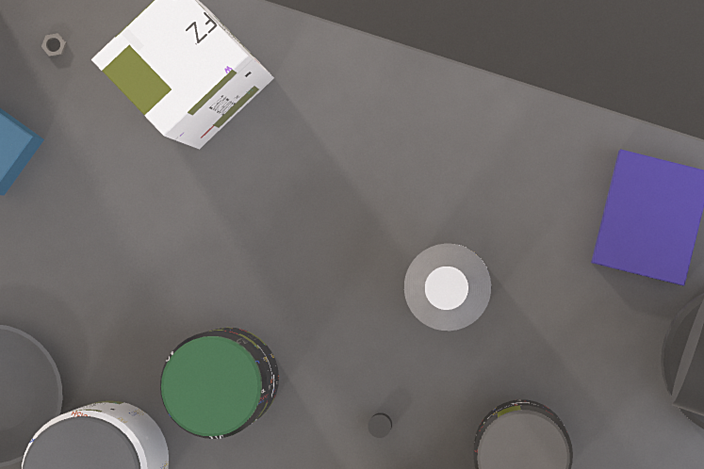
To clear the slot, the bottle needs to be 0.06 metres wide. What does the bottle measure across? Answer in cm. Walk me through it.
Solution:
Distance: about 181.2 cm
Opposite edges: (404, 287), (490, 287)
Span in pixels = 490 - 404 = 86 px
Focal length: about 2560 px
Real span = distance * span in pixels / focal length = 181.2 * 86 / 2560 = 6.1 cm
